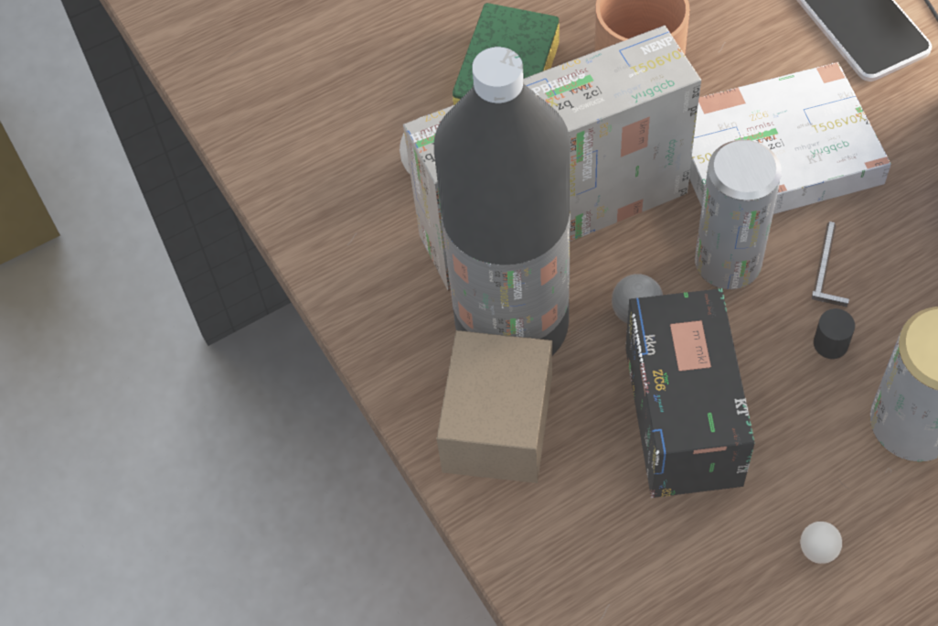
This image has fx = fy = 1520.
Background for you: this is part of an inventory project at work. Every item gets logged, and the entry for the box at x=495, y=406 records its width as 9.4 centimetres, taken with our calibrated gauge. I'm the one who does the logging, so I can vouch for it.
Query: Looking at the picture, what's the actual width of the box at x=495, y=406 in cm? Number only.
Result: 9.4
